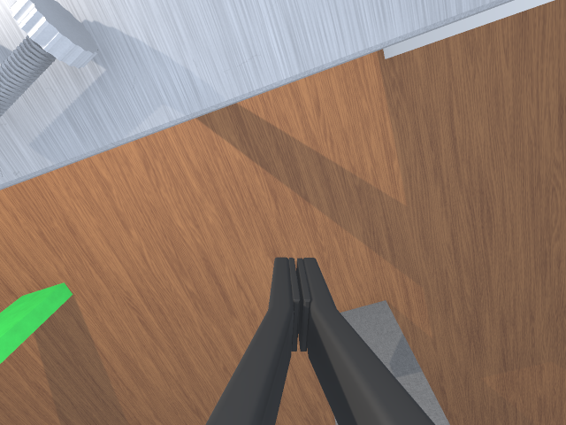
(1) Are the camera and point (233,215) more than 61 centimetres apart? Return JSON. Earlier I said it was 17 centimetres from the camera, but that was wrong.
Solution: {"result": true}
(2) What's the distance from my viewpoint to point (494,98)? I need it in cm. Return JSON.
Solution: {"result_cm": 103}
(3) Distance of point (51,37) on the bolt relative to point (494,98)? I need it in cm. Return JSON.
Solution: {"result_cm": 128}
